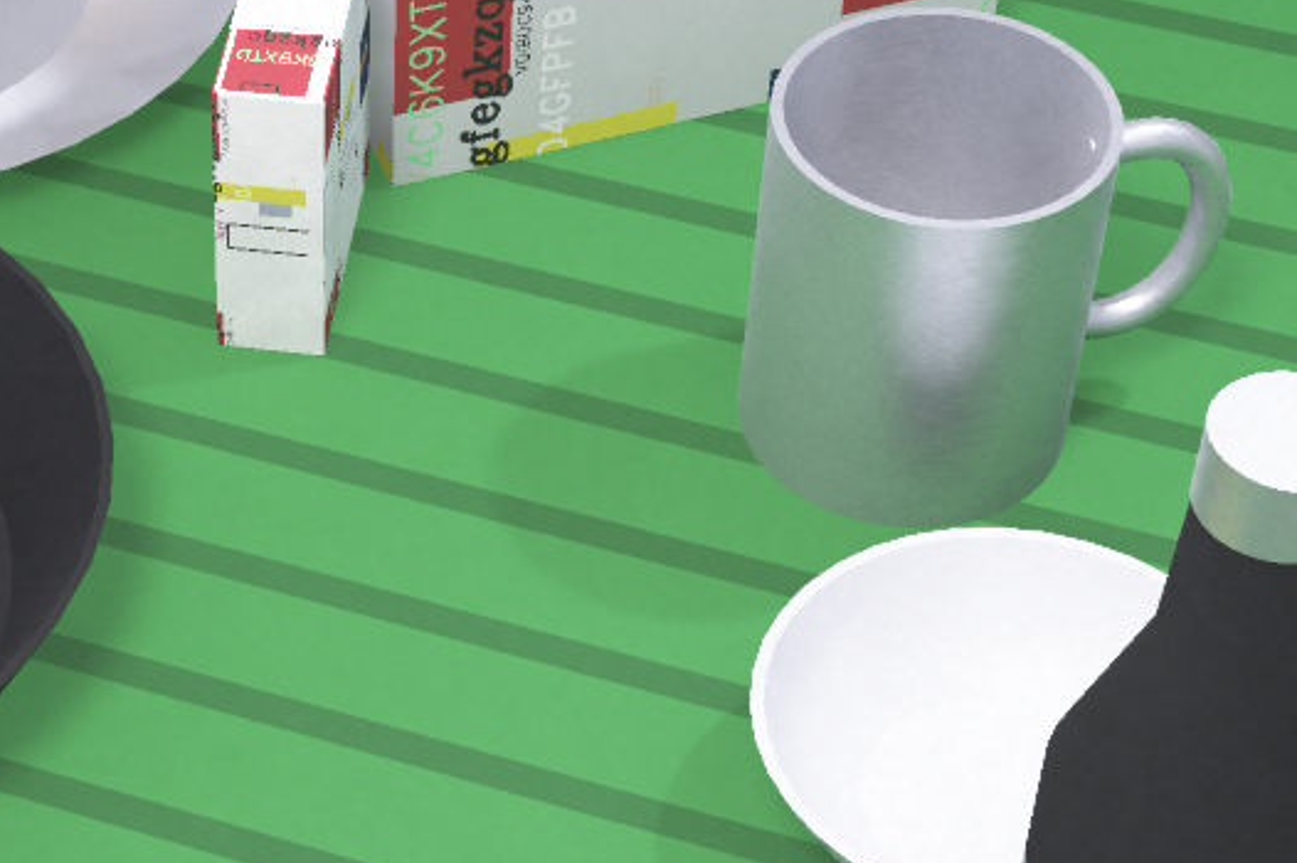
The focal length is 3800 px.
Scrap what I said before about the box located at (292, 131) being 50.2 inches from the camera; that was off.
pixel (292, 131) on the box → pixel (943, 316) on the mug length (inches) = 6.6
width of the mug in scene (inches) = 3.8
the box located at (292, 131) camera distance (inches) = 37.6
